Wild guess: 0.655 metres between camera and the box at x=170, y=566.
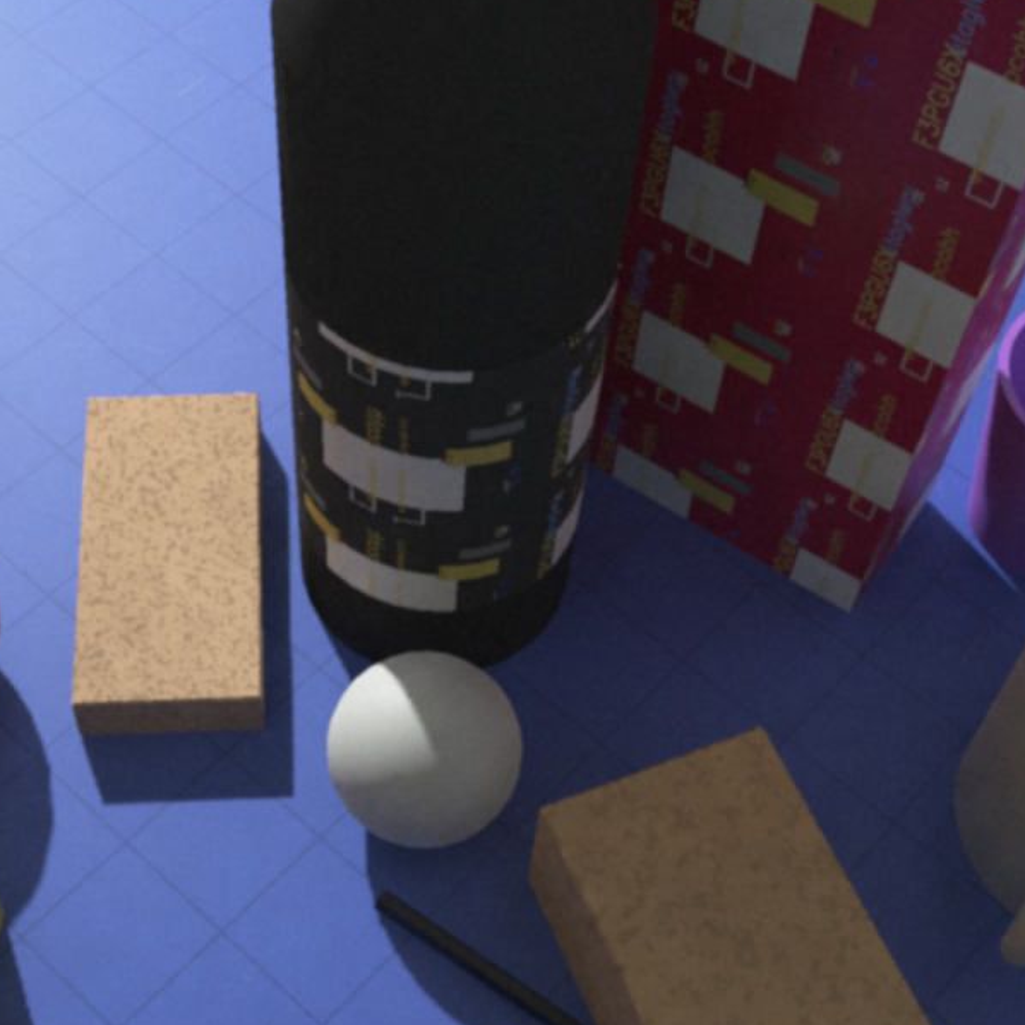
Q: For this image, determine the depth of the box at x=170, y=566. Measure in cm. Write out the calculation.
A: Real span ≈ 5.7 cm
Edge pixels: (79, 563), (261, 563)
Span in the image = 261 - 79 = 182 px
Focal length ≈ 1920 px
Distance = focal length × real span / span in the image = 1920 × 5.7 / 182 = 60.1 cm
